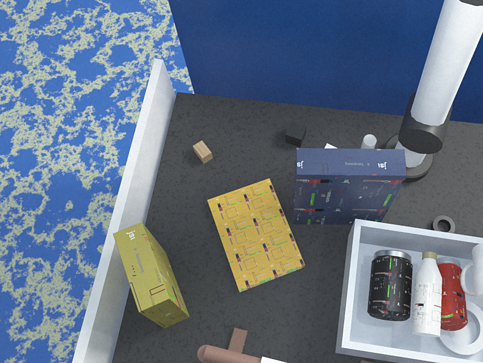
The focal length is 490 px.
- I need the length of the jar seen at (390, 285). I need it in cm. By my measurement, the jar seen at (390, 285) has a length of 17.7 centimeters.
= 17.7
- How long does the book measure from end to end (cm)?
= 27.6
